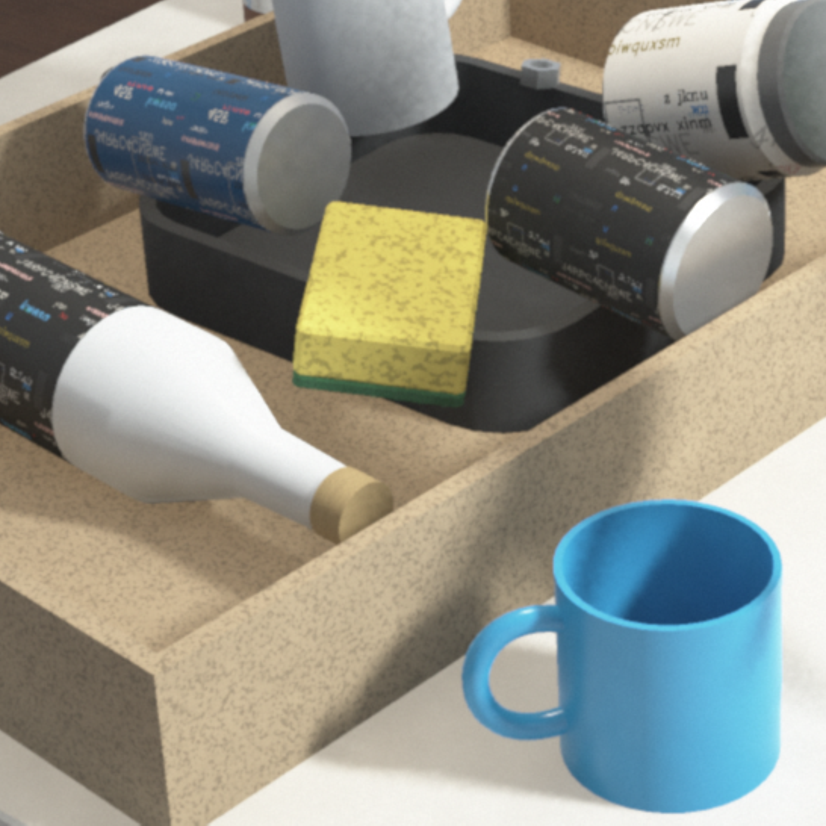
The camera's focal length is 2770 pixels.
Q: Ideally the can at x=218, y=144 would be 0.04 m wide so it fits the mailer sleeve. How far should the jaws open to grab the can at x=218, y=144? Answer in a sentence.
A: It's about 0.06 m across.
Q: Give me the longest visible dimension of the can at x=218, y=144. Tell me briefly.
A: Looks like 0.13 m.
